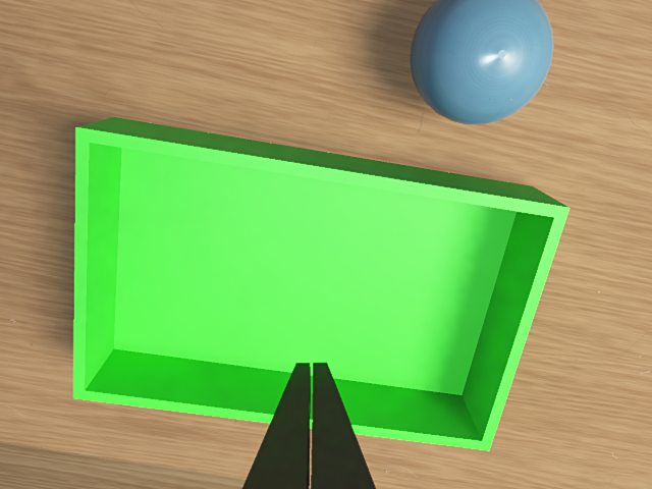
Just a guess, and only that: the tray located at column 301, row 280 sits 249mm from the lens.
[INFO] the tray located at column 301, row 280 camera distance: 326mm
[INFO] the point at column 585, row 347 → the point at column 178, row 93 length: 304mm
